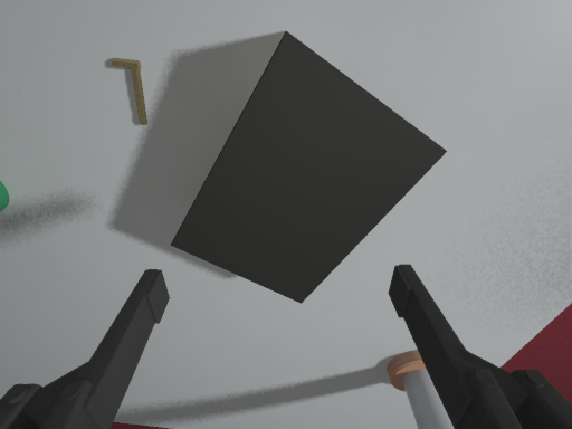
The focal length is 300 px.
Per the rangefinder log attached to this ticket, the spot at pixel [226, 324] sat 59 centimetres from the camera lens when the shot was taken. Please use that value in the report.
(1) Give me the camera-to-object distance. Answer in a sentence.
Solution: No need to estimate: it's 59 centimetres.
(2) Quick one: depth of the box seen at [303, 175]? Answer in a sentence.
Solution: The camera is 32 centimetres from the box seen at [303, 175].
